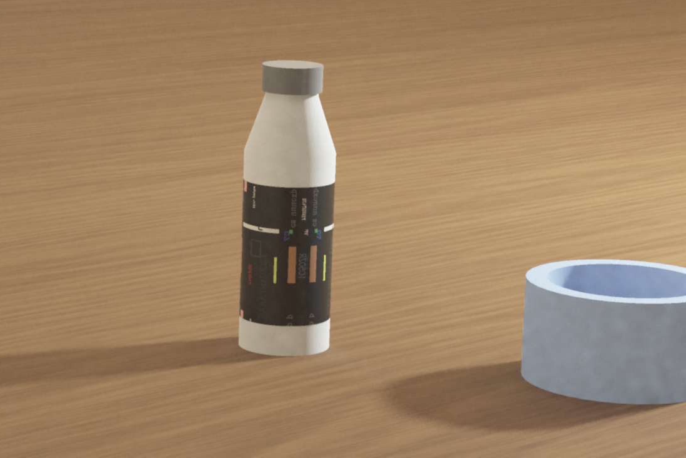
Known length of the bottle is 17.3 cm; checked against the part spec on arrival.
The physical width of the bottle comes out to 5.3 cm.
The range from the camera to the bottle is 139.2 cm.
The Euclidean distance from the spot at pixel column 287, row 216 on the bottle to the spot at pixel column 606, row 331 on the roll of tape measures 20 cm.
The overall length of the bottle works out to 17.3 cm.
